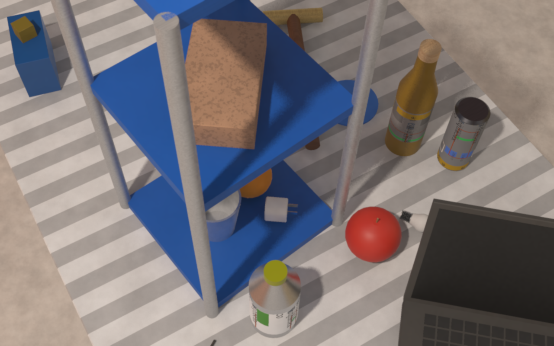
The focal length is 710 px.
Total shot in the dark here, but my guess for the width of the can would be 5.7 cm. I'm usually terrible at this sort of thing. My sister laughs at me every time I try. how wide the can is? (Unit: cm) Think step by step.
Distance ≈ 107.8 cm
Opposite edges: (447, 126), (478, 140)
Size in the image = sqrt((478 - 447)^2 + (140 - 126)^2) = 34 px
Real size = distance * size in the image / focal length = 107.8 * 34 / 710 = 5.2 cm
